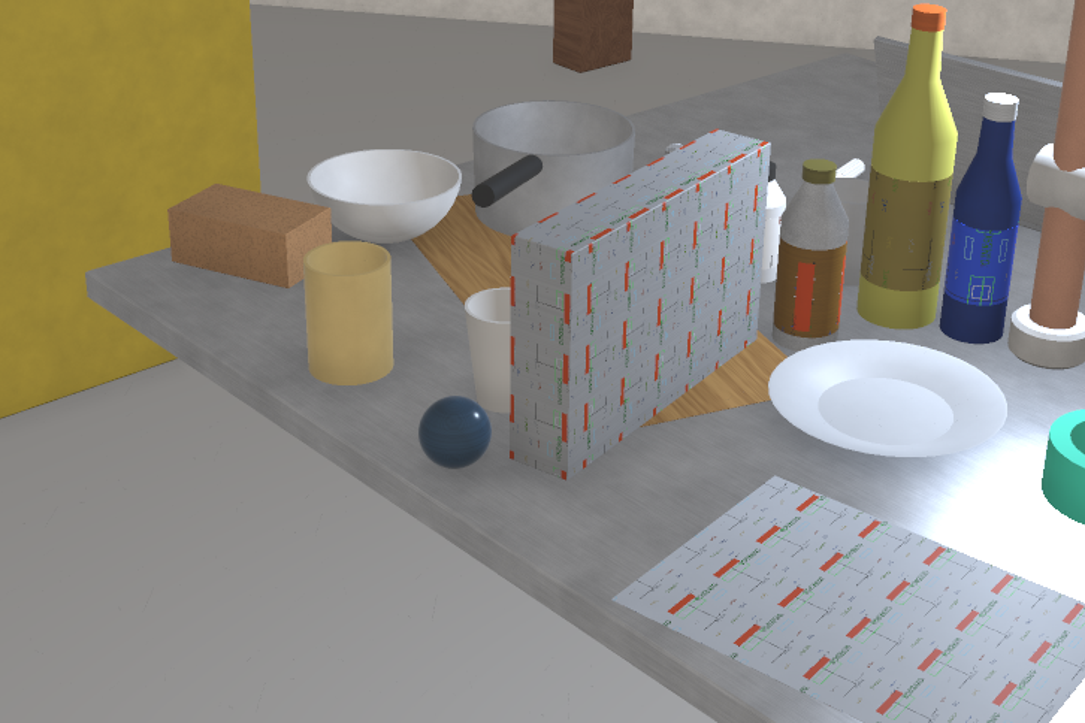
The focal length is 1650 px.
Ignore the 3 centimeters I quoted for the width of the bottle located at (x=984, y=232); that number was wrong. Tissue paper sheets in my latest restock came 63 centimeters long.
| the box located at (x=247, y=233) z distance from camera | 156 centimeters |
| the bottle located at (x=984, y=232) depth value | 149 centimeters |
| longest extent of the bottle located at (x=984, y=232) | 24 centimeters |
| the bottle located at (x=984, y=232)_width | 6 centimeters |
